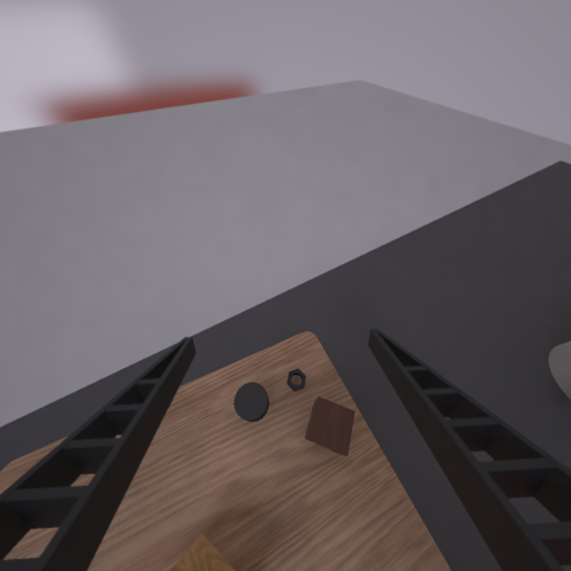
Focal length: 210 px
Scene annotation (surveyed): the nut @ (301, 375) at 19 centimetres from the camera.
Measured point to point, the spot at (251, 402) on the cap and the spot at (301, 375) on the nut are 4.9 centimetres apart.
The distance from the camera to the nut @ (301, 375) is 19 centimetres.
